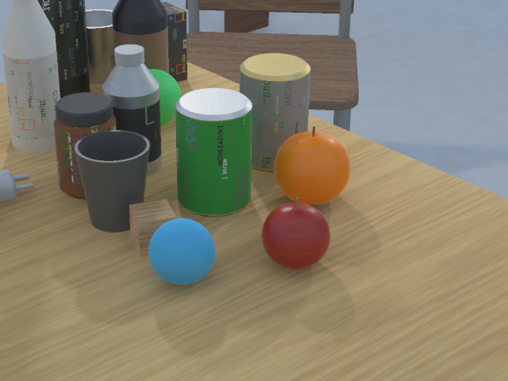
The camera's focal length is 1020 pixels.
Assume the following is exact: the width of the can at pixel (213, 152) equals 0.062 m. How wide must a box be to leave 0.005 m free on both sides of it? 0.072 m
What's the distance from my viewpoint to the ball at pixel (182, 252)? 0.744 m
